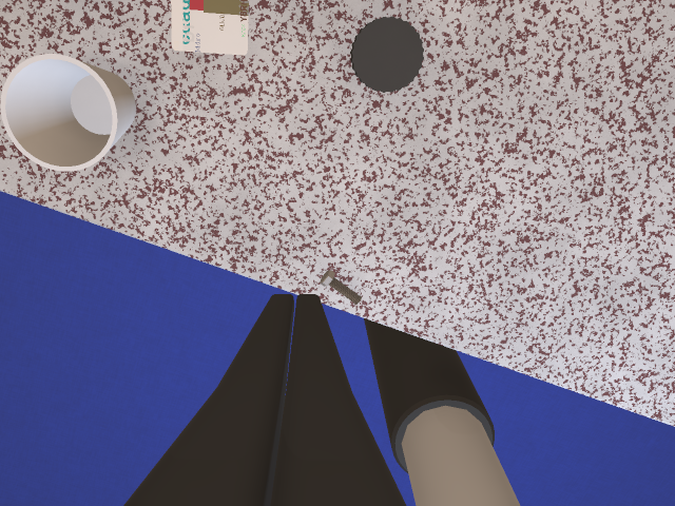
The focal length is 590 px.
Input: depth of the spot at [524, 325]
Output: Approximately 501 mm.
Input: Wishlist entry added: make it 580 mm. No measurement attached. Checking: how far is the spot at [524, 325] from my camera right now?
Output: Approximately 501 mm.
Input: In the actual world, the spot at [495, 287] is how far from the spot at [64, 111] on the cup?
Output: Approximately 357 mm.
